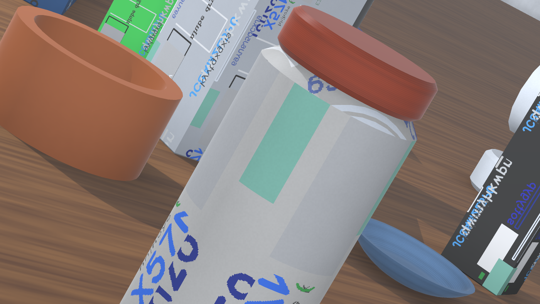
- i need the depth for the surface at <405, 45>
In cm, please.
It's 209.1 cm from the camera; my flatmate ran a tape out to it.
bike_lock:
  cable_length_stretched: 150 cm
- 209.1cm
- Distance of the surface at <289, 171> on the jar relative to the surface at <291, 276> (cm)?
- 3.6cm
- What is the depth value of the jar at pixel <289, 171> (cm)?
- 46.1cm
